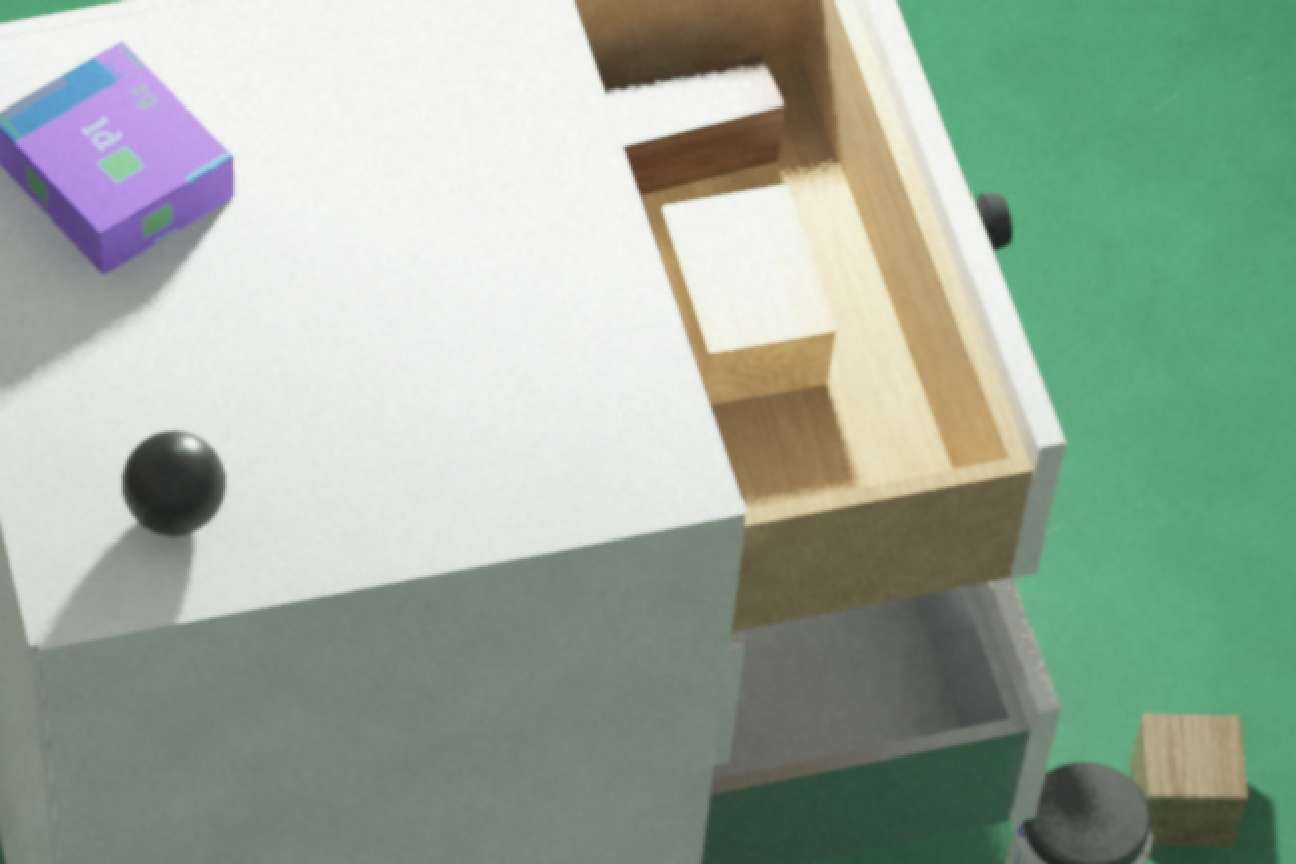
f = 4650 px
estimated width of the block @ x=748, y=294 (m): 0.07
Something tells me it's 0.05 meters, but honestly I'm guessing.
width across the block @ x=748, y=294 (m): 0.07
